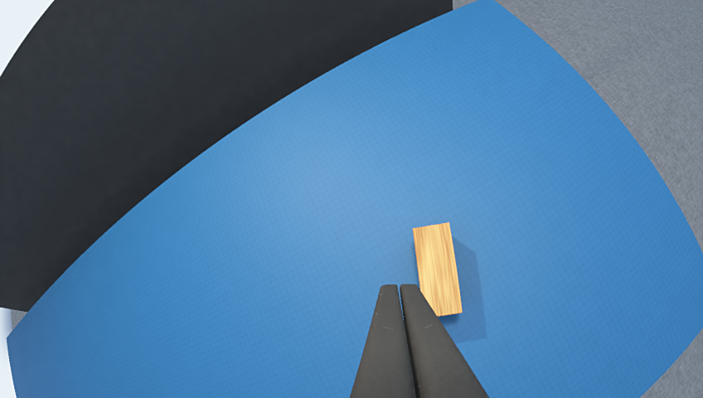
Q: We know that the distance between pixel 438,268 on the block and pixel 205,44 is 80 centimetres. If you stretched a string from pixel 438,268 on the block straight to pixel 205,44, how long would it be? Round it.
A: 80 centimetres
